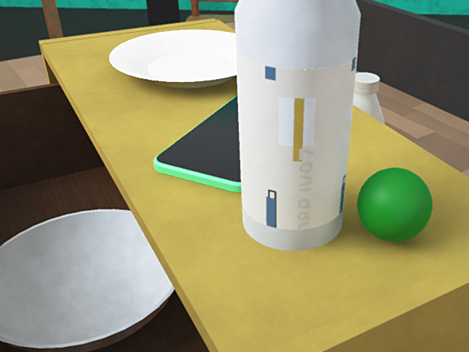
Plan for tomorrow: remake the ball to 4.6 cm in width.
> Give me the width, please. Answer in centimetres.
4.1 cm
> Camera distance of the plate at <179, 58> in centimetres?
55 cm
